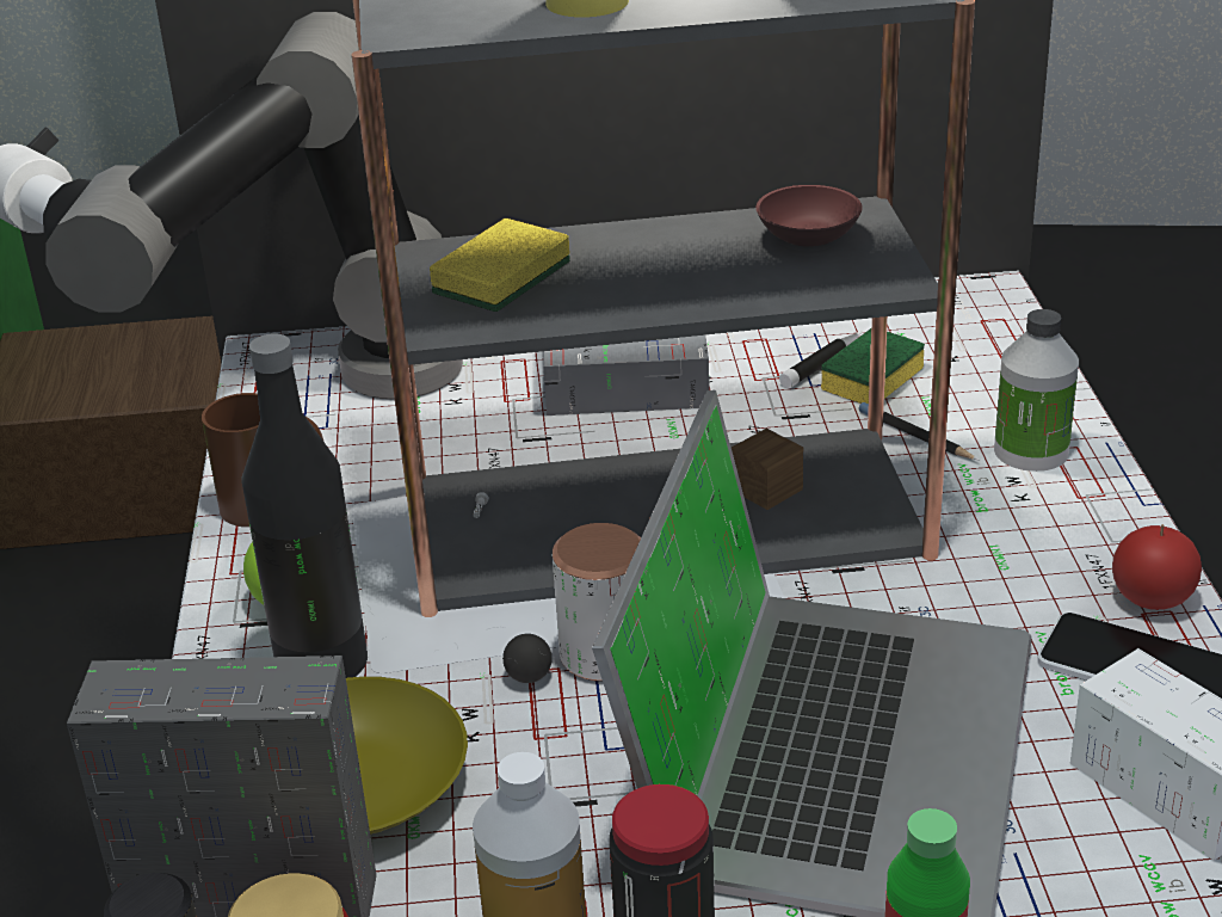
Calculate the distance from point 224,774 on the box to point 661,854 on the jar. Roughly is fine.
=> 28 cm
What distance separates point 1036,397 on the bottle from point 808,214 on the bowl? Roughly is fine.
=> 28 cm
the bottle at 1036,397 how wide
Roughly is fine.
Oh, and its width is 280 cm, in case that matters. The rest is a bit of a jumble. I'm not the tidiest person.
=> It looks closer to 7 cm, so I'd double-check that 280 cm.
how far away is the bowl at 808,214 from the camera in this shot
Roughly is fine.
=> 159 cm
